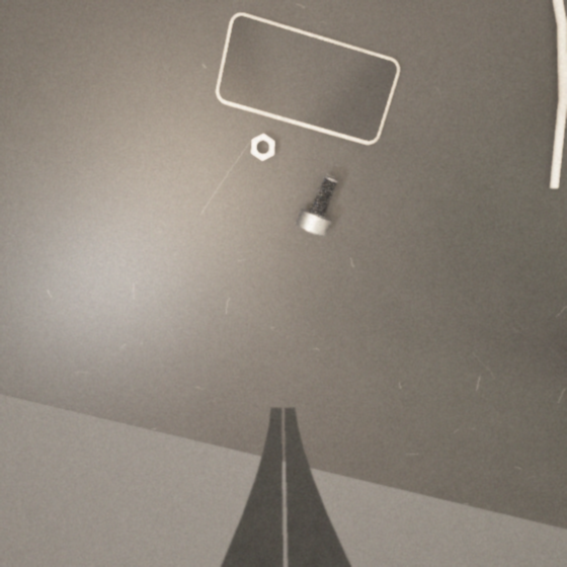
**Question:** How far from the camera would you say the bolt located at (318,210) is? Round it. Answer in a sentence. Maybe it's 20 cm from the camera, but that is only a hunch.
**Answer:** The distance from the camera to the bolt located at (318,210) is 38 cm.

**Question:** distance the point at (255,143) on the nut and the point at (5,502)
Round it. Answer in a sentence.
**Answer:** The Euclidean distance from the point at (255,143) on the nut to the point at (5,502) measures 182 cm.

